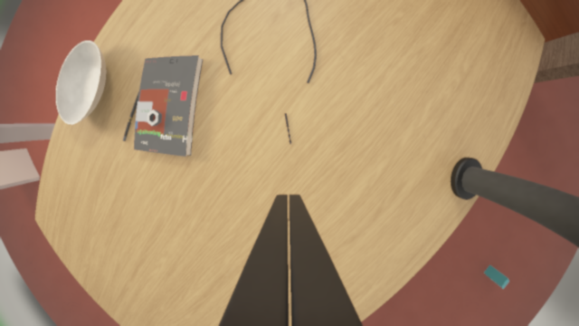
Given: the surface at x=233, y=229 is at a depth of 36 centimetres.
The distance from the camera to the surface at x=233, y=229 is 36 centimetres.
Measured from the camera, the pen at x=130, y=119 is 34 centimetres away.
